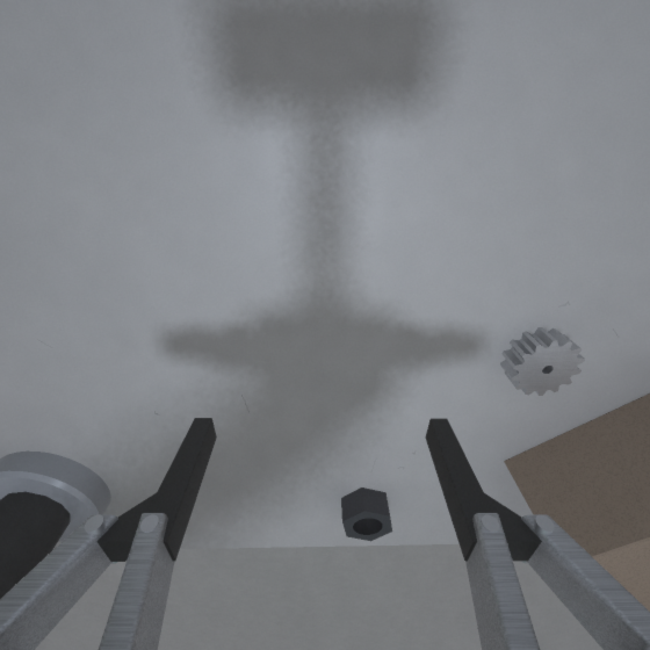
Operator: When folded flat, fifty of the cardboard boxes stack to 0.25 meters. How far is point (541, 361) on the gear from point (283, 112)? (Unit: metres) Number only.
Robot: 0.191
